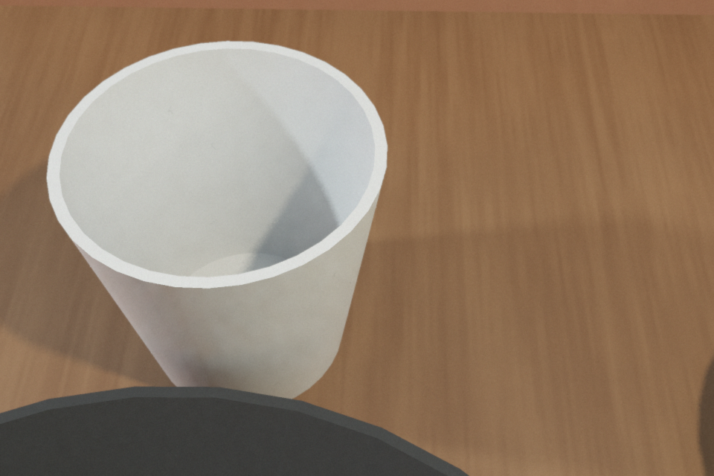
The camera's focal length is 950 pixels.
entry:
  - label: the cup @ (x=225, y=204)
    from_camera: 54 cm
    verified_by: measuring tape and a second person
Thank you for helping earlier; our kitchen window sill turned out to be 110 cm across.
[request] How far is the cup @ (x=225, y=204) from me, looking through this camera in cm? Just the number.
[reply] 54
